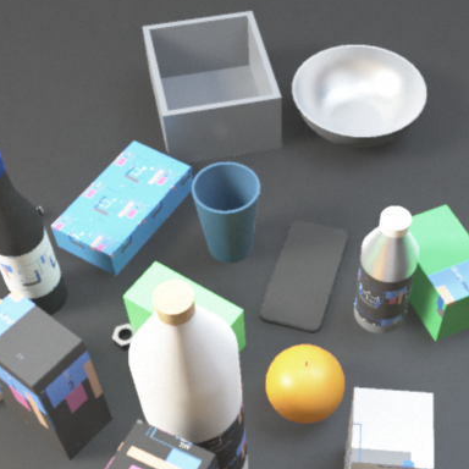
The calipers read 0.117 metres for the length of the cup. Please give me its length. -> 0.117 metres
